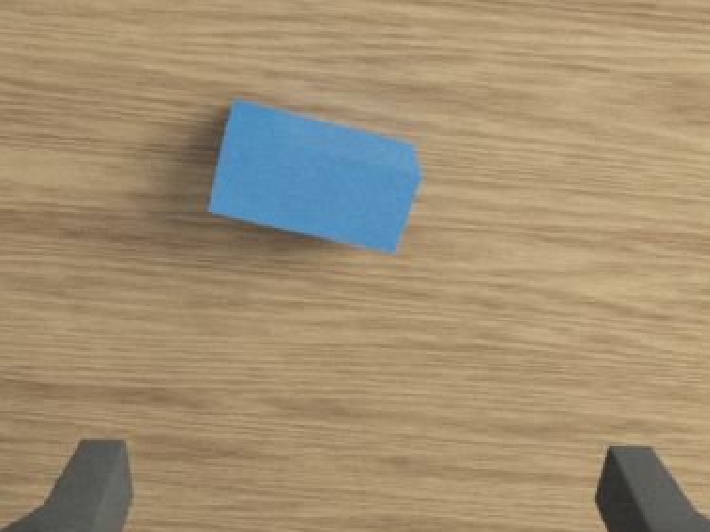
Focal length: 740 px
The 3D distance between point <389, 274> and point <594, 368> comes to 0.114 metres.
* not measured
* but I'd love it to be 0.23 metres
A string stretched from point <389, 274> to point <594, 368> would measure 0.114 metres.
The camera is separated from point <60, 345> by 0.341 metres.
